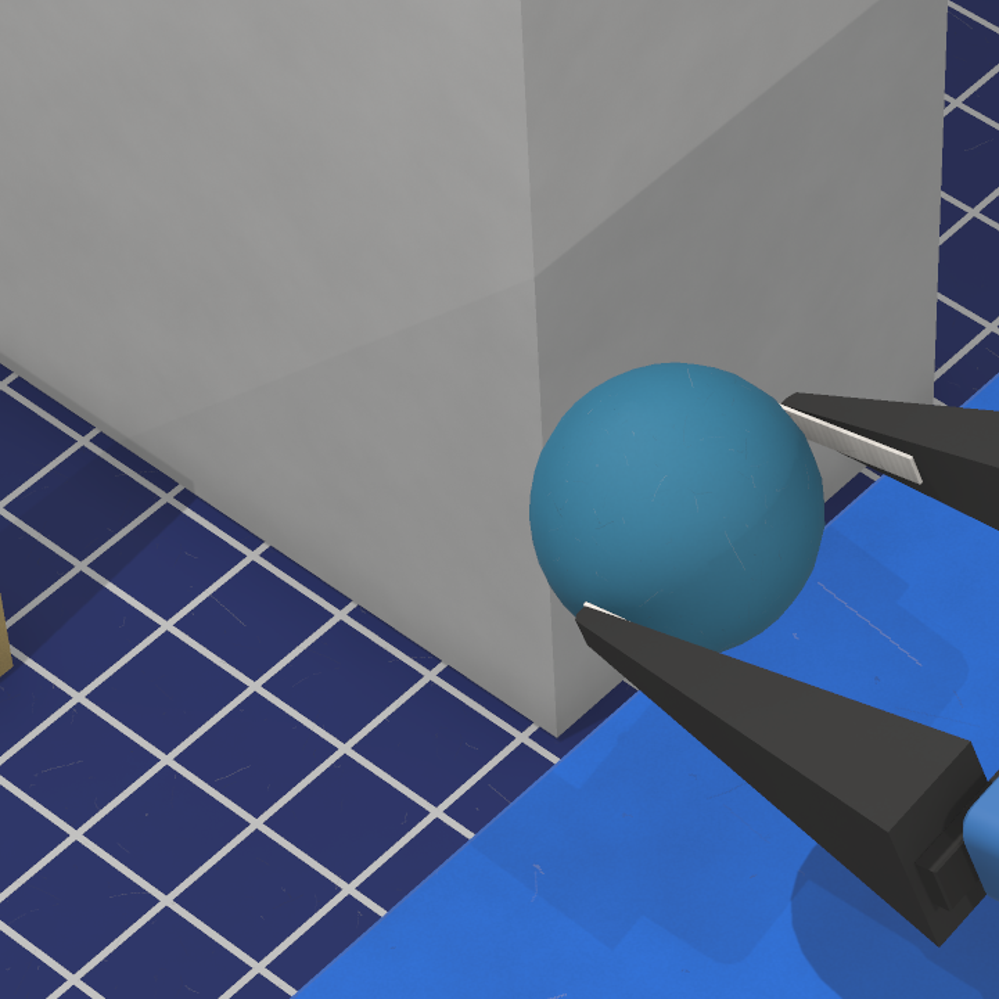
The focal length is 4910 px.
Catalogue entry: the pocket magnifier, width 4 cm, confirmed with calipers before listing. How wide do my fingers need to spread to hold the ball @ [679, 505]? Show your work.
Distance ≈ 109.5 cm
Opposite edges: (537, 466), (822, 535)
Apparent span = √((822 − 537)² + (535 − 466)²) = 293 px
Real span = distance × apparent span / focal length = 109.5 × 293 / 4910 = 6.5 cm
